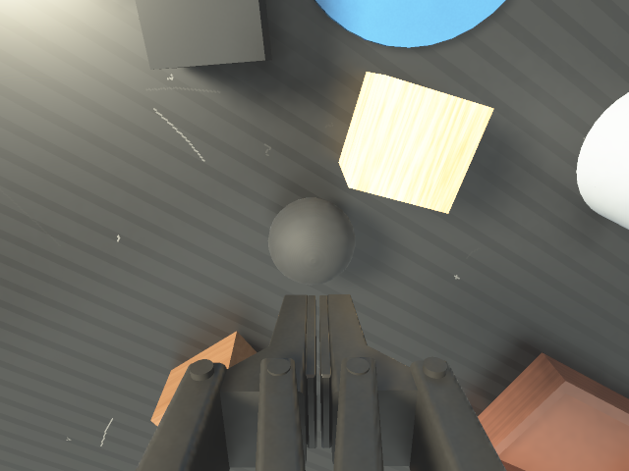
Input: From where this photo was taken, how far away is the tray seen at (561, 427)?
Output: 253 millimeters.
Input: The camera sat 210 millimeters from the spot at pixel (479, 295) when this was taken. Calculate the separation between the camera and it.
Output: 210 millimeters.
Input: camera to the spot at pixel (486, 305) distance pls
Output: 213 millimeters.
